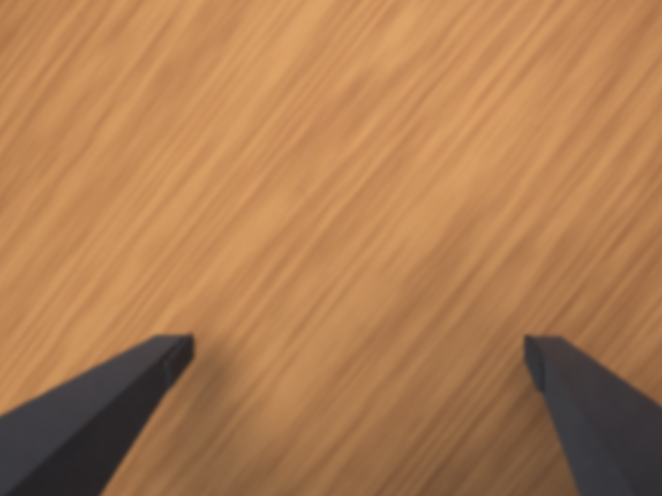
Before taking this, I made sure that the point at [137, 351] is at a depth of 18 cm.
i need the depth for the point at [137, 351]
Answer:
18 cm
